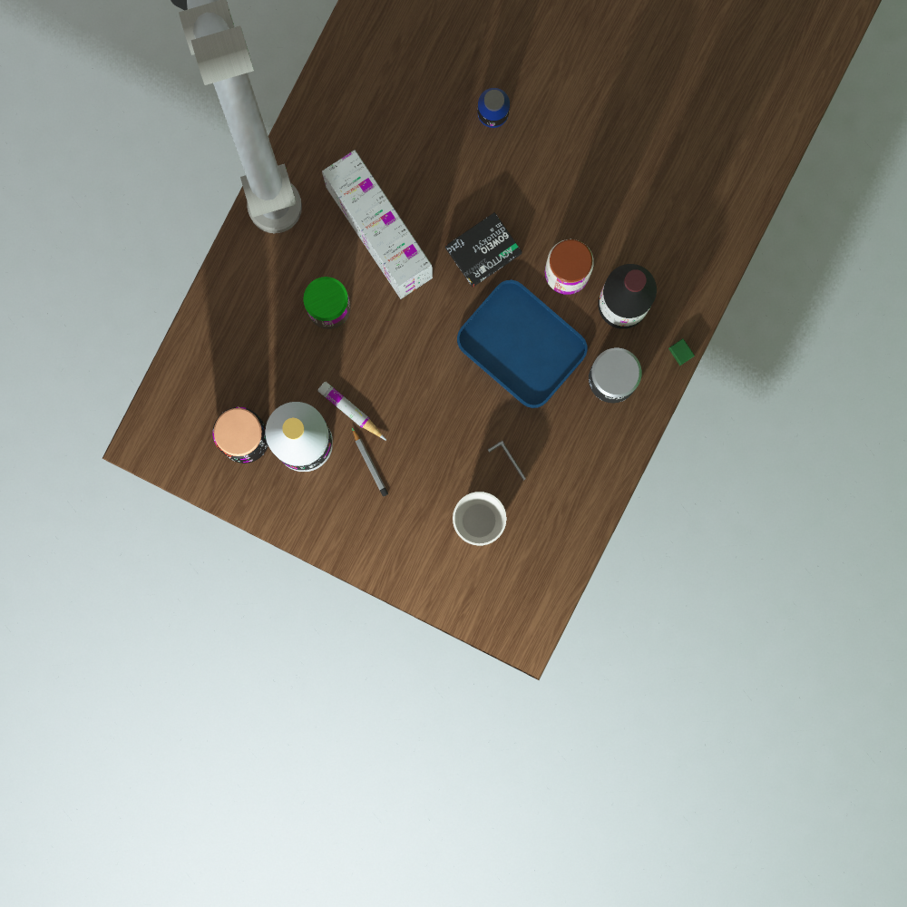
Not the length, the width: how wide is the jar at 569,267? It's about 0.07 m across.
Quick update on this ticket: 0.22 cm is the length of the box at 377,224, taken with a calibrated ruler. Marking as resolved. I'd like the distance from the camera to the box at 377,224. 4.3 m from the camera.
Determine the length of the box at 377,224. 0.22 cm can't be right. It looks like about 0.22 m.
